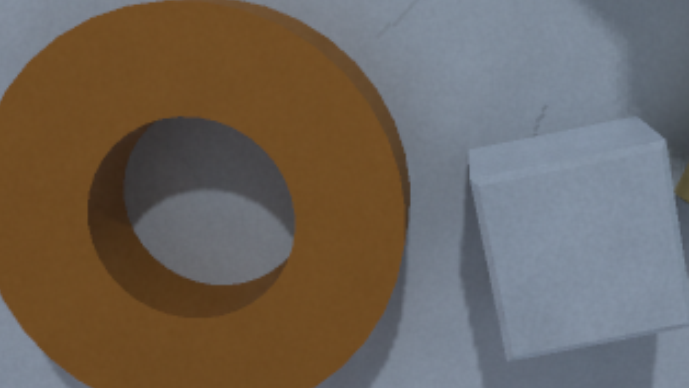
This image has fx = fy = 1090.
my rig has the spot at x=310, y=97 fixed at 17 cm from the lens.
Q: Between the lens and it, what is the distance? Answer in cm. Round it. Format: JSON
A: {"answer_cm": 17}
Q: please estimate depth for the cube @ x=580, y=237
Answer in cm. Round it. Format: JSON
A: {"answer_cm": 16}
